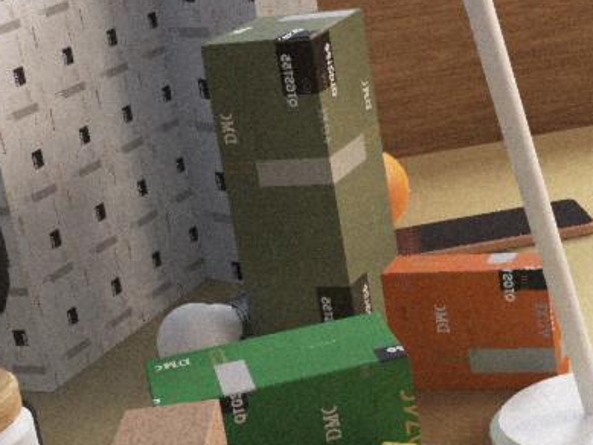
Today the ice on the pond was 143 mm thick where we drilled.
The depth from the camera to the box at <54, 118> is 950 mm.
